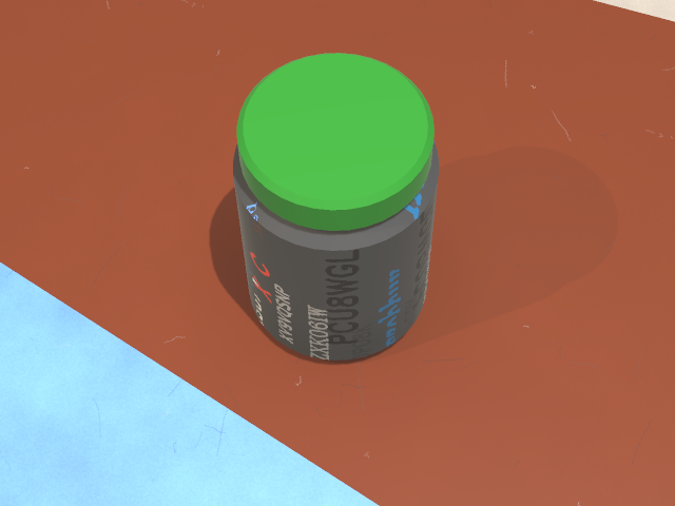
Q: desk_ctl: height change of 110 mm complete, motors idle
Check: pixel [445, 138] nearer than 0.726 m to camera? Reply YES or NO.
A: YES
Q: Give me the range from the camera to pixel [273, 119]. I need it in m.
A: 0.376
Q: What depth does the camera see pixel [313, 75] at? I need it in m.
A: 0.385
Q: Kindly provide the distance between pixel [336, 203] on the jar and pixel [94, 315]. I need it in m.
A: 0.133
